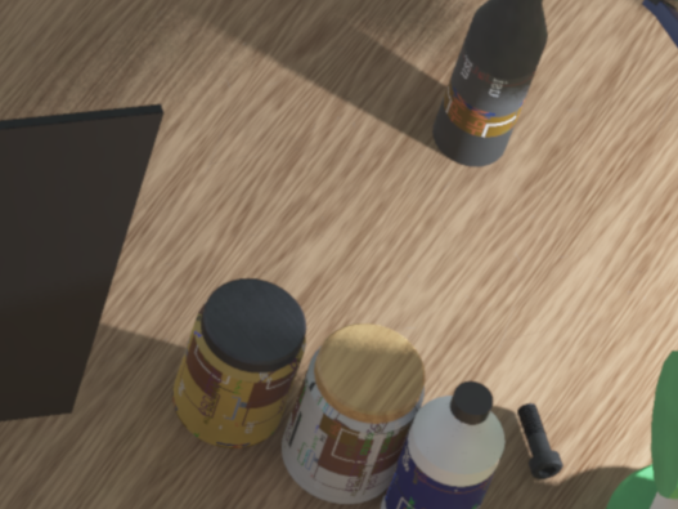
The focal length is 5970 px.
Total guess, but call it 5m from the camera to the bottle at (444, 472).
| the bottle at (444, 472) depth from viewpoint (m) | 4.36 |
